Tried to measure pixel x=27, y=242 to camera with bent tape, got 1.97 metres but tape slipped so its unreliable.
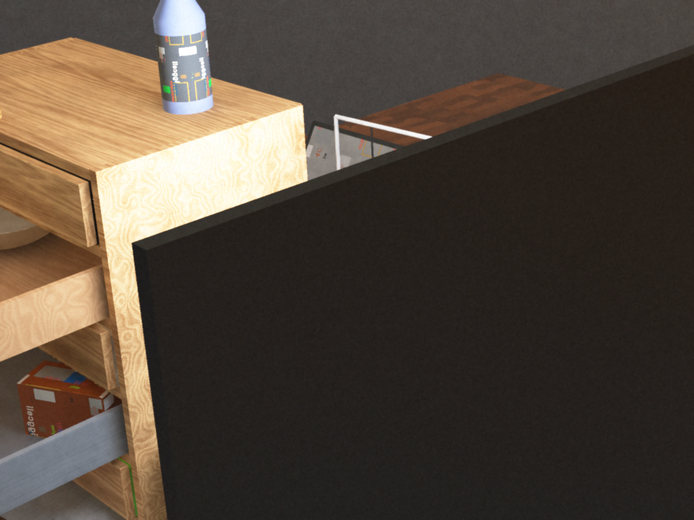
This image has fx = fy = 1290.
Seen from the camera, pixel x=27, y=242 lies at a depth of 1.62 metres.
